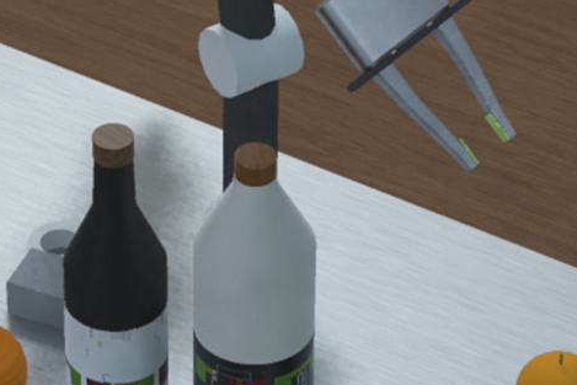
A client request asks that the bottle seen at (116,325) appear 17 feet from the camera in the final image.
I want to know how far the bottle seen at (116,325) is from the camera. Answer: 9.7 feet
